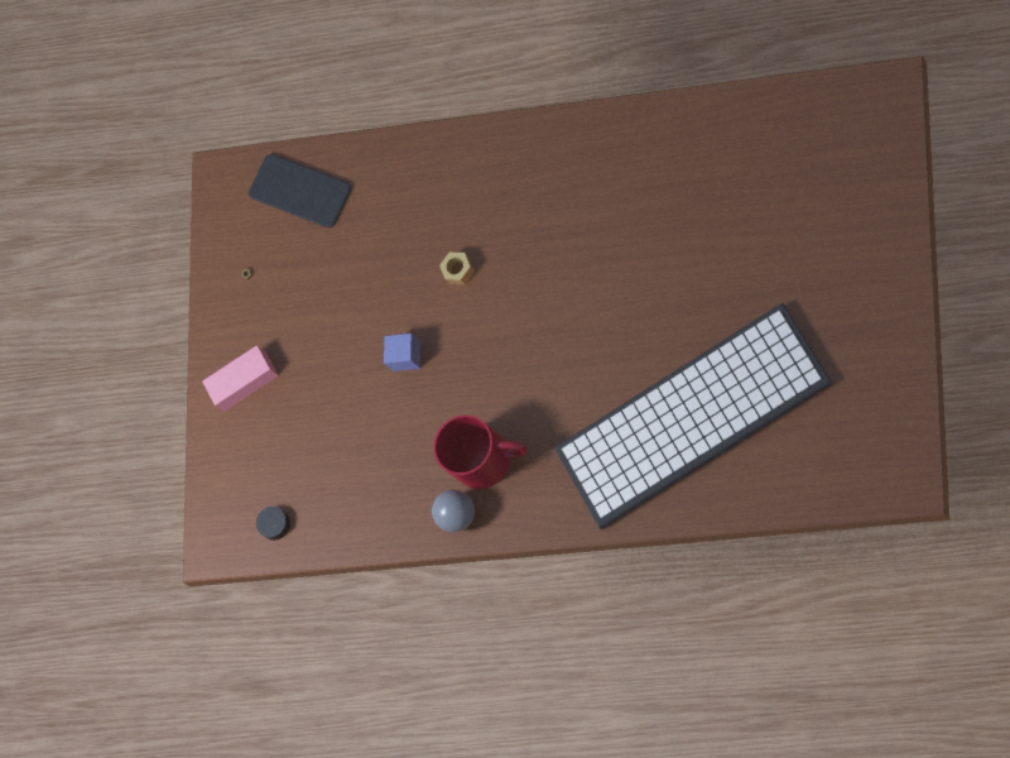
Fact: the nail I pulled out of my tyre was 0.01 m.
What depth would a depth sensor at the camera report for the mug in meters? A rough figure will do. 4.3 m
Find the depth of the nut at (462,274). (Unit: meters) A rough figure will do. 4.4 m
